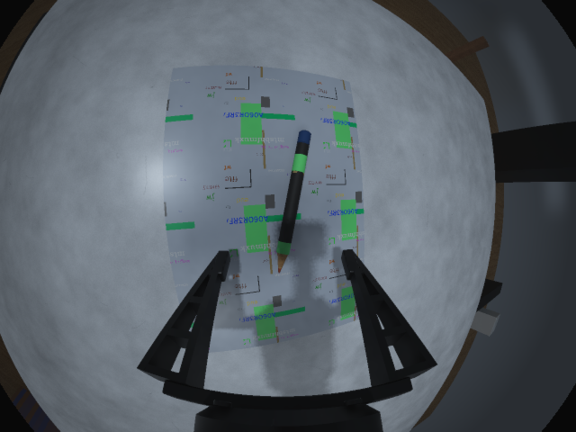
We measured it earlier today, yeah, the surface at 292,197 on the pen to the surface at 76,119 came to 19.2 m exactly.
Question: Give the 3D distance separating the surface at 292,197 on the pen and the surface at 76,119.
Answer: Roughly 19.2 centimeters. The 19.2 m figure must have the wrong number or unit.

